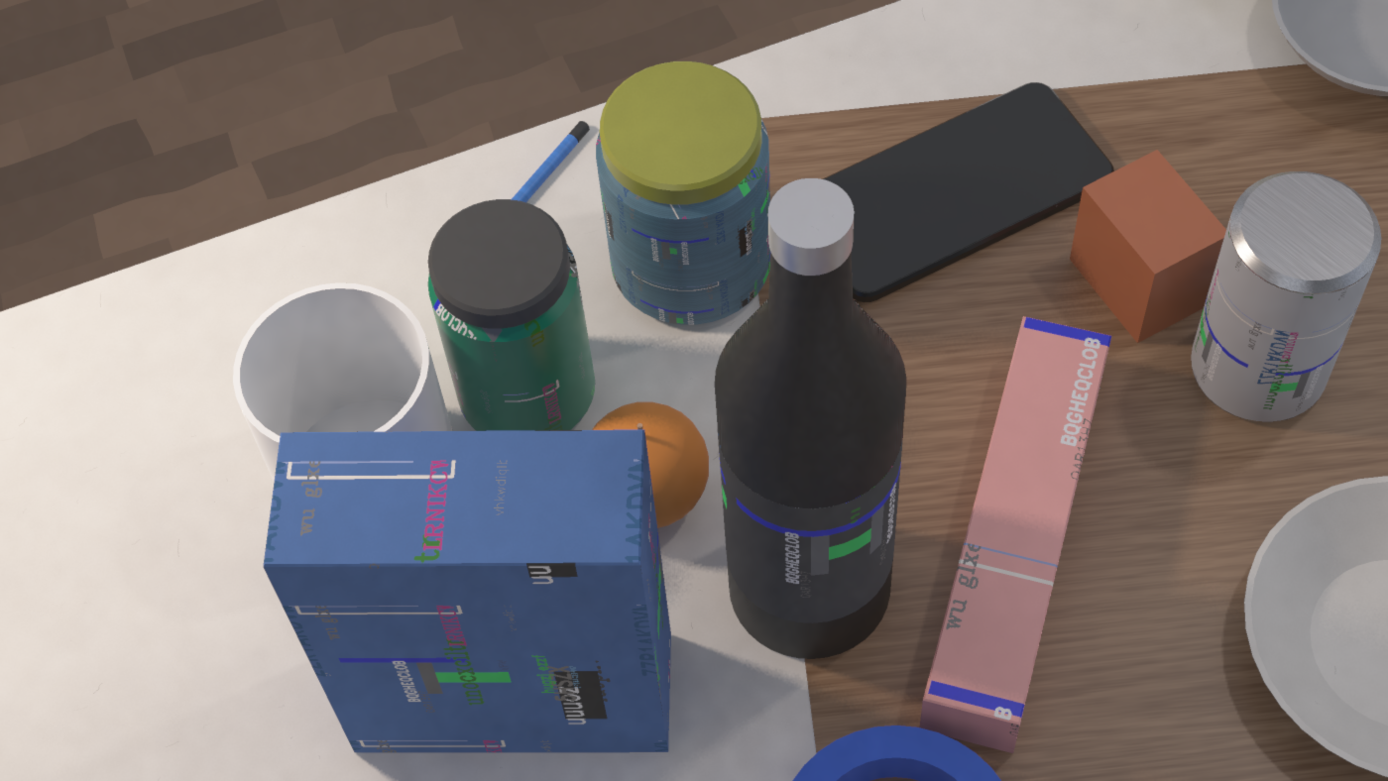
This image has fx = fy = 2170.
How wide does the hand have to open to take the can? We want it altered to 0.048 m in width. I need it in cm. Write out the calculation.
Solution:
Depth ≈ 98.0 cm
Edges: (1213, 273), (1351, 319)
Apparent size = √((1351 − 1213)² + (319 − 273)²) = 145 px
True size = depth × apparent size / focal length = 98.0 × 145 / 2170 = 6.5 cm
